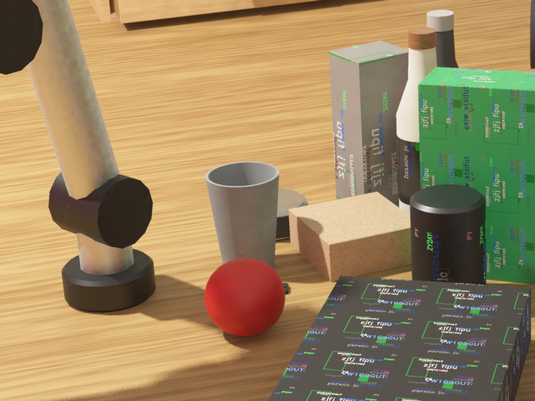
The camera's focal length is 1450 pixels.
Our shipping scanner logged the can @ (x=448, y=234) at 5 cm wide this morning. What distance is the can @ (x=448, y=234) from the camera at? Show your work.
Physical size ≈ 5.0 cm, as given
Edge pixels: (411, 234), (485, 234)
Size in pixels = 485 − 411 = 74 px
Distance from the camera = focal length × physical size / size in pixels = 1450 × 5.0 / 74 = 98.0 cm
